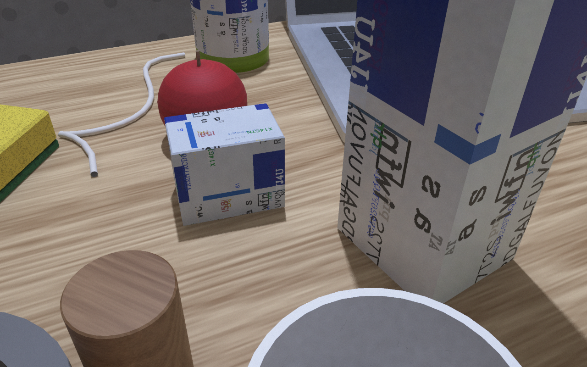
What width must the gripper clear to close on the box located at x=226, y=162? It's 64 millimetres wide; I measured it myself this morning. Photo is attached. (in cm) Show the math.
Actual size = 6.4 cm (given)
No estimate is needed, so the answer is 6.4 cm.
